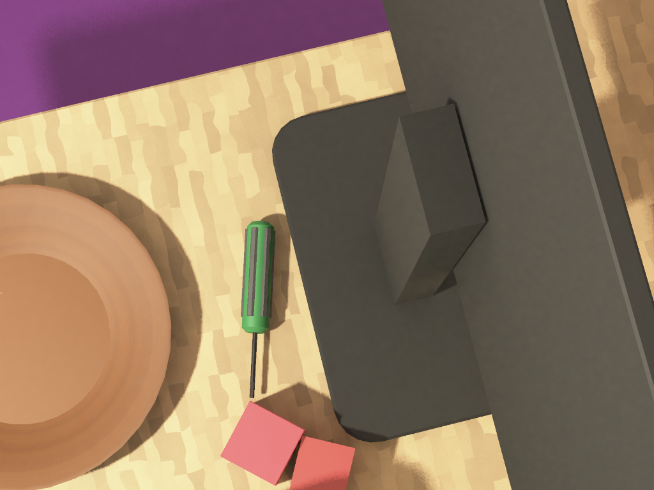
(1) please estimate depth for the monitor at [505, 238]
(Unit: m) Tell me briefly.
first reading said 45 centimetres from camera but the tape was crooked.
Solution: 0.525m or so.
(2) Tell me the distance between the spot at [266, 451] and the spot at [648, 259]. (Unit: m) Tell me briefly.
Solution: About 0.281m, straight-line.
